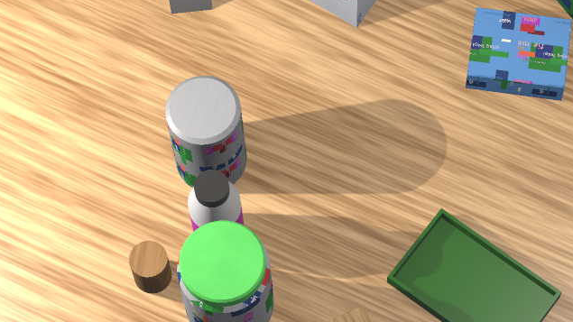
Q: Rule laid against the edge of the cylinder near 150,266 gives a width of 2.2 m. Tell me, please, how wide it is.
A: I think there's been a mix-up: it looks like 0.03 m, not 2.2 m.
